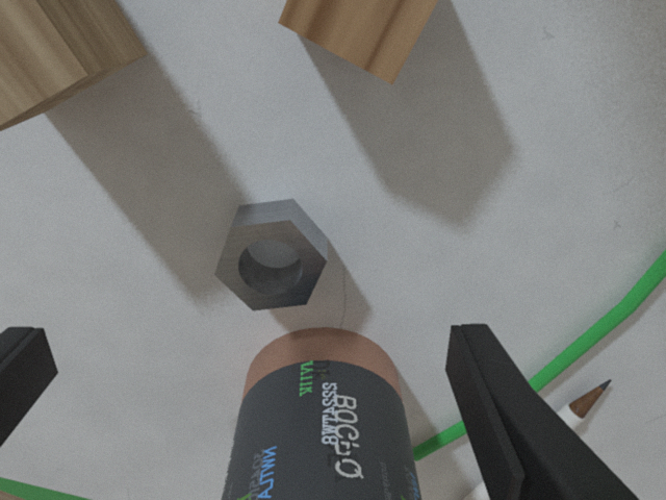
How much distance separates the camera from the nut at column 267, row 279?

The camera sees the nut at column 267, row 279 at a depth of 0.128 metres.

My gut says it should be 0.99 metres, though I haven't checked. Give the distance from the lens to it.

Seen from the camera, the nut at column 267, row 279 lies at a depth of 0.128 metres.

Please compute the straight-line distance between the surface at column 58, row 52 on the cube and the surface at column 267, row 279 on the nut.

The 3D distance between the surface at column 58, row 52 on the cube and the surface at column 267, row 279 on the nut comes to 0.072 metres.

